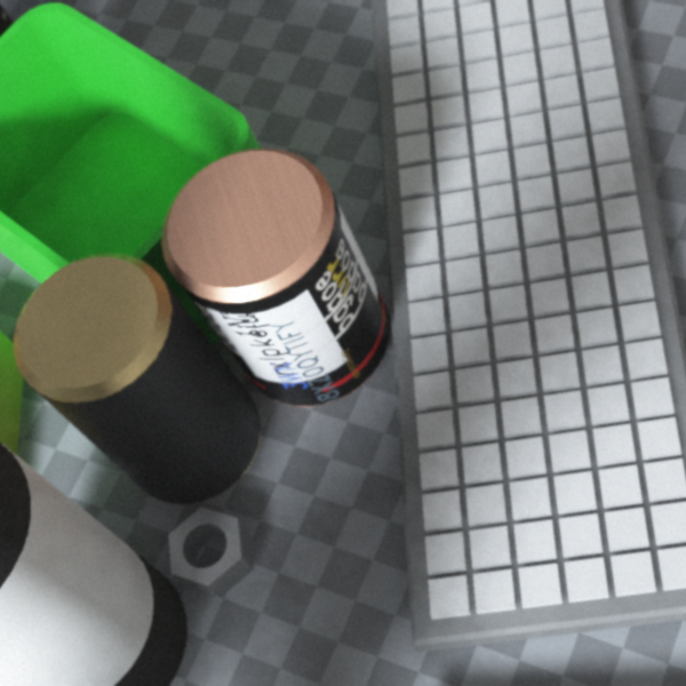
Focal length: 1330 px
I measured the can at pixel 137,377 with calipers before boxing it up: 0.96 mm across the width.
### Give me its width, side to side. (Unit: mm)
It looks closer to 64 mm, so I'd double-check that 0.96 mm.

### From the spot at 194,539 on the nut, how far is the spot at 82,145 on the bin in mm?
246 mm

